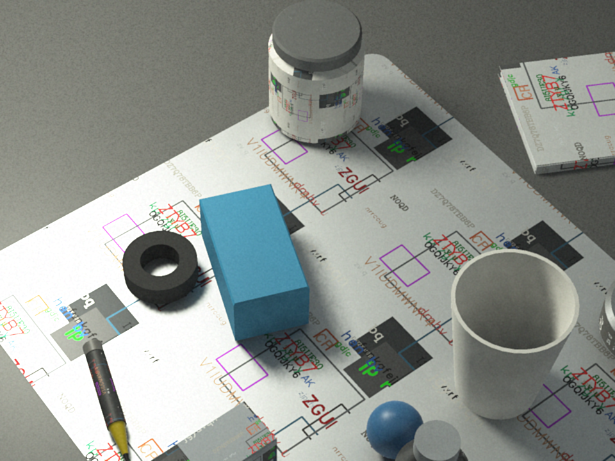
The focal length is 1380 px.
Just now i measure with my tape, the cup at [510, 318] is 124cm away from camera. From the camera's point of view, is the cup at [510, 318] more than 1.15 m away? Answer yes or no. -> Yes.
